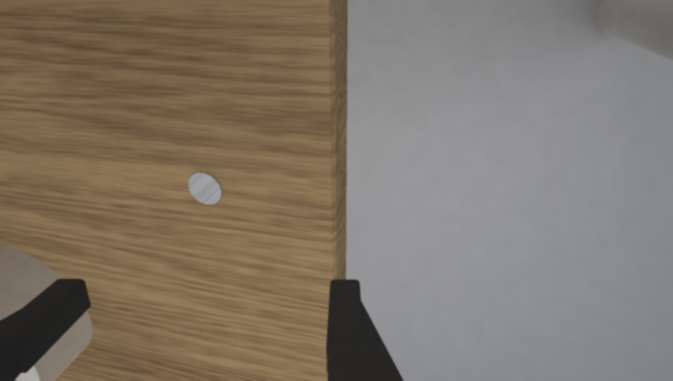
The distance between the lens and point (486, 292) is 126.1 cm.
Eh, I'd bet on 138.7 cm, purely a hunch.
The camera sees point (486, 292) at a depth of 126.1 cm.
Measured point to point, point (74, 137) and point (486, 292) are 125 cm apart.
